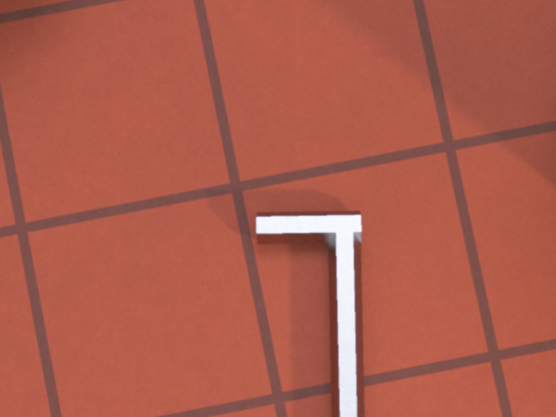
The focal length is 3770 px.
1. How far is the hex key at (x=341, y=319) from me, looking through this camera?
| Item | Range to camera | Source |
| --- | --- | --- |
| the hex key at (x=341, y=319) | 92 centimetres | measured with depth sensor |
92 centimetres
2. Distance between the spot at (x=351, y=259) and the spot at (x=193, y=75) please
6.2 centimetres
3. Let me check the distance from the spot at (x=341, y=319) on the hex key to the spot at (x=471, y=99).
6.6 centimetres
